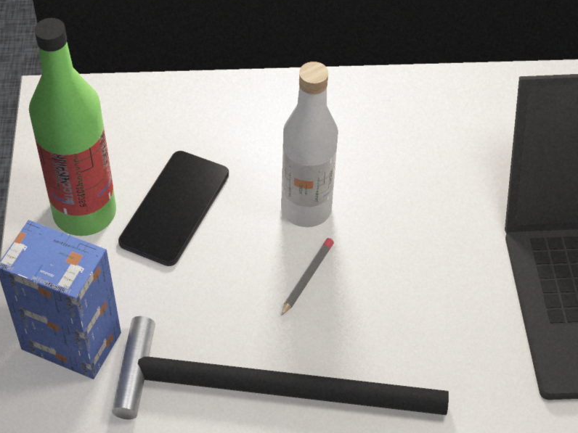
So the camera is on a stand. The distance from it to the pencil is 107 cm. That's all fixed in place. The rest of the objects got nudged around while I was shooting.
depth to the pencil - 107 cm
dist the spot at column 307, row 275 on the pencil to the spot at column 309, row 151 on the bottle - 12 cm
